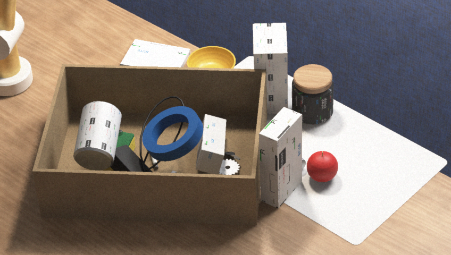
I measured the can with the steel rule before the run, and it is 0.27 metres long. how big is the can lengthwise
0.27 metres
